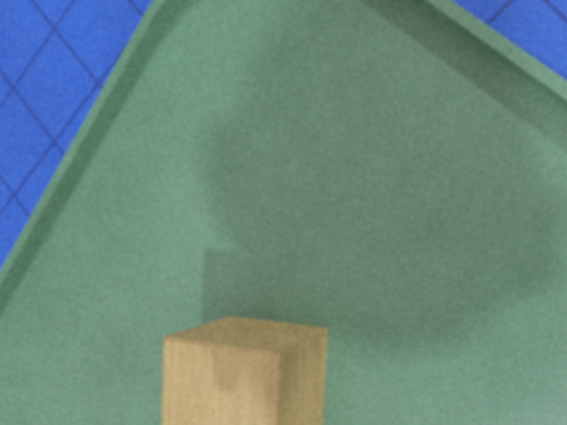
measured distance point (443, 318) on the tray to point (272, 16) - 4.3 in
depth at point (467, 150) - 5.6 in
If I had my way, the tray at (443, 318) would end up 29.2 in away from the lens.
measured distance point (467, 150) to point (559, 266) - 1.6 in
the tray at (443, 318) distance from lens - 5.6 in
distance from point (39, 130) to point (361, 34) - 5.3 in
